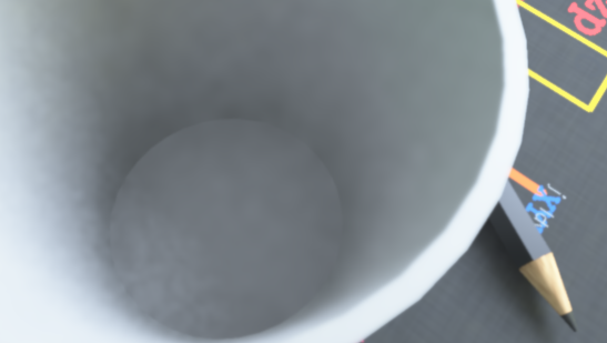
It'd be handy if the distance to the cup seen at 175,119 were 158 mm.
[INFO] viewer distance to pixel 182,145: 157 mm
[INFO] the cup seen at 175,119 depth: 154 mm
